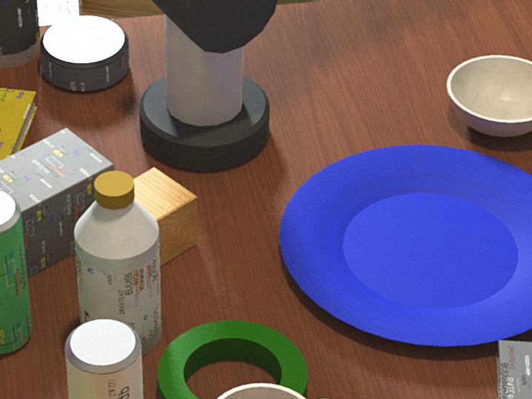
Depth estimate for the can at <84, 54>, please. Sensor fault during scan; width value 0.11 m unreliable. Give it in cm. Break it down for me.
Real size ≈ 8.4 cm
Opposite edges: (40, 54), (128, 54)
Apparent size = 128 − 40 = 88 px
Focal length ≈ 1710 px
Distance from the camera = focal length × real size ÷ apparent size = 1710 × 8.4 ÷ 88 = 163.2 cm
